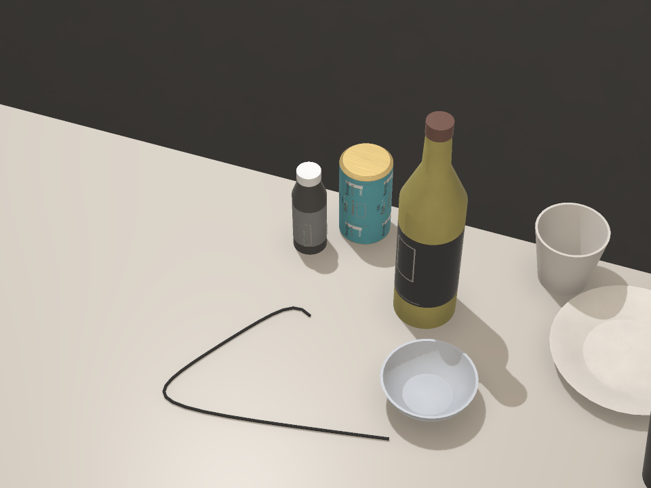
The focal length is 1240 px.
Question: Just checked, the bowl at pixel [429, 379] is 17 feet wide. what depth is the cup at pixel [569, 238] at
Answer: 5.1 feet

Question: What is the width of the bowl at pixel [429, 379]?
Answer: It looks closer to 0.4 feet, so I'd double-check that 17 feet.

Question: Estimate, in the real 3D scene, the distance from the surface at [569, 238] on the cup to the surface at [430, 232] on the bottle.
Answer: 0.8 feet

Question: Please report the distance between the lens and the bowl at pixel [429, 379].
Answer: 4.7 feet

